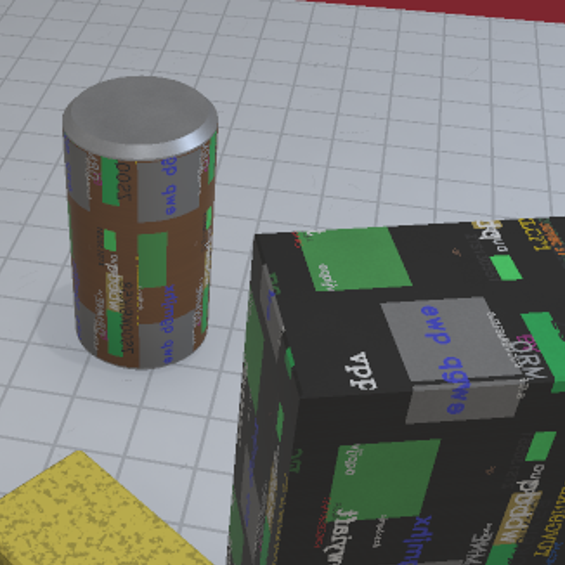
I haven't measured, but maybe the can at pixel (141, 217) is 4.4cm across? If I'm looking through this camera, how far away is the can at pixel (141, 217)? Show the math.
Real size ≈ 6.2 cm
Opposite edges: (70, 222), (212, 222)
Size in the image = 212 - 70 = 142 px
Focal length ≈ 1040 px
Depth = focal length × real size / size in the image = 1040 × 6.2 / 142 = 45.4 cm
